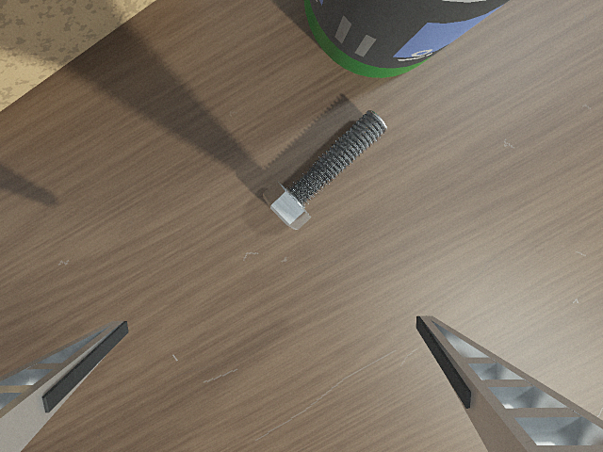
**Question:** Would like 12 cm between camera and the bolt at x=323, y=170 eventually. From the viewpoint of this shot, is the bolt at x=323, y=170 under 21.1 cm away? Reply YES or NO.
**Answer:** YES

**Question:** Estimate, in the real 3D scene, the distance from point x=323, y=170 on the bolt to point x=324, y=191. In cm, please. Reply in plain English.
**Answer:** My estimate is 1.6 cm.

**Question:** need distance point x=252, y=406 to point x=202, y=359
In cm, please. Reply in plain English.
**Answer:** Close to 3.6 cm.

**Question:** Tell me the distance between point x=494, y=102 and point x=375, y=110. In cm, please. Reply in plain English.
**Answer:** ~5.3 cm

